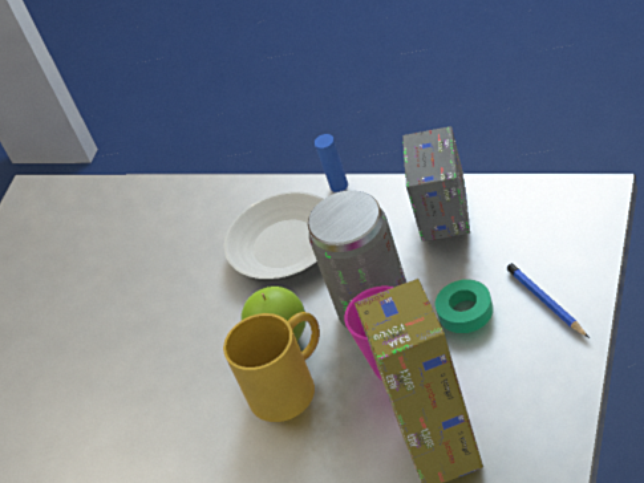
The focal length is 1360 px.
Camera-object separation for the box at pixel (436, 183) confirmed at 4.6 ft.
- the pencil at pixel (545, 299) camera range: 4.4 ft.
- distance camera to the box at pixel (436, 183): 4.6 ft.
